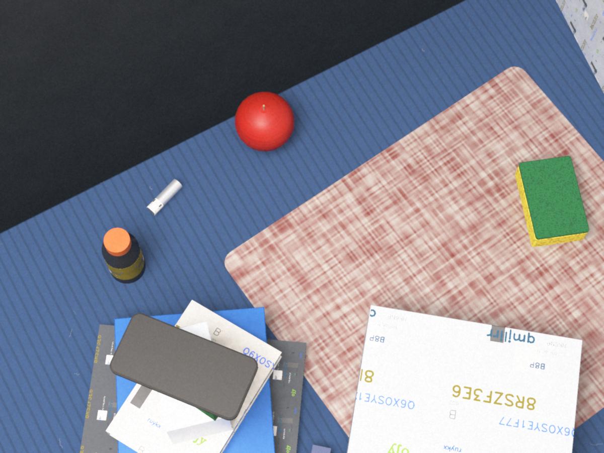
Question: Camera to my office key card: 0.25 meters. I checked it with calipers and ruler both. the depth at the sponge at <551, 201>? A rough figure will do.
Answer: 1.4 meters

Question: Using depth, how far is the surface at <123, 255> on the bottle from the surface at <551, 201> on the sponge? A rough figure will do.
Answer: 0.5 meters

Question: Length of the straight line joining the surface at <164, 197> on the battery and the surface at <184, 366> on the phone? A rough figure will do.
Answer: 0.3 meters

